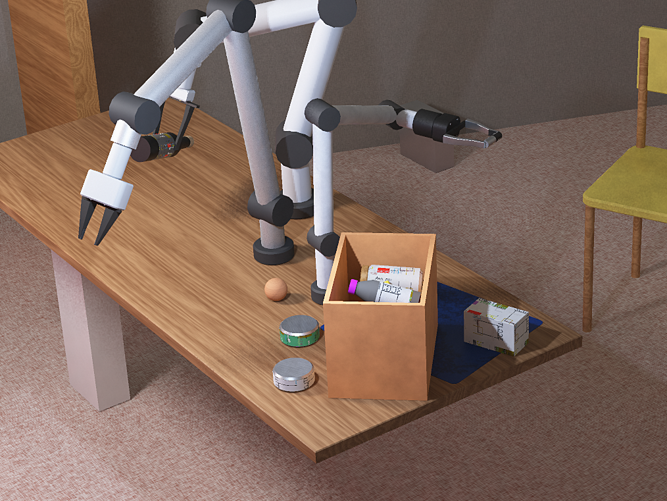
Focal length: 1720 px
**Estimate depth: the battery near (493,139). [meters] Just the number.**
3.88

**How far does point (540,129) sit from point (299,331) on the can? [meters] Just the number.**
3.13

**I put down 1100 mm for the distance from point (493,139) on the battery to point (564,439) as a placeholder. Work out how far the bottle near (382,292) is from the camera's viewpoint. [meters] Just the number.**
3.42

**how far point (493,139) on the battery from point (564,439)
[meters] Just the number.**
1.2

